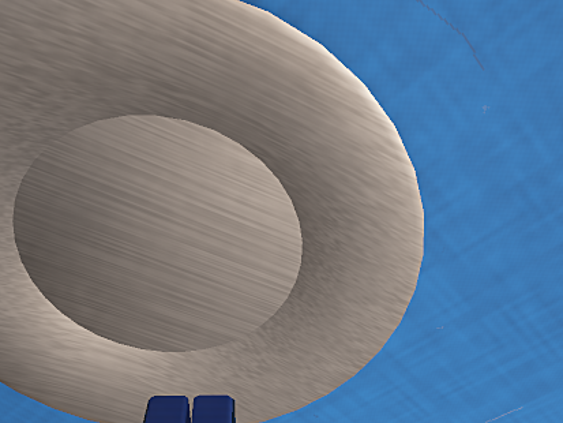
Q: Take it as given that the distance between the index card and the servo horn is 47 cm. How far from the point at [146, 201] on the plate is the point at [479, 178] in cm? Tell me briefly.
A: That's roughly 12 cm.
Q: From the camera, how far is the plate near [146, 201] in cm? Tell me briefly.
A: Depth: 17 cm.
